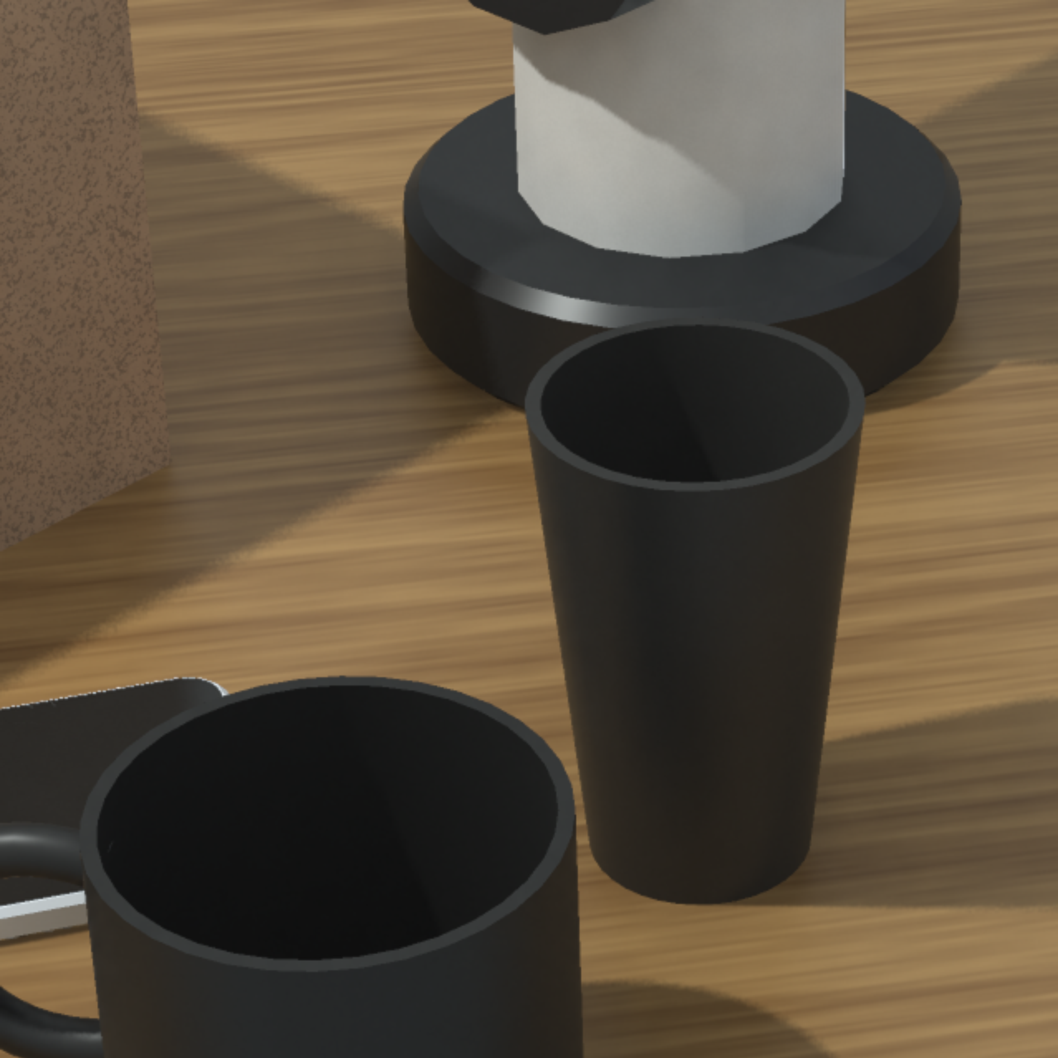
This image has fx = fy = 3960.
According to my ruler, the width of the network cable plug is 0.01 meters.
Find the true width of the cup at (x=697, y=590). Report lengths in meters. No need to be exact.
0.06
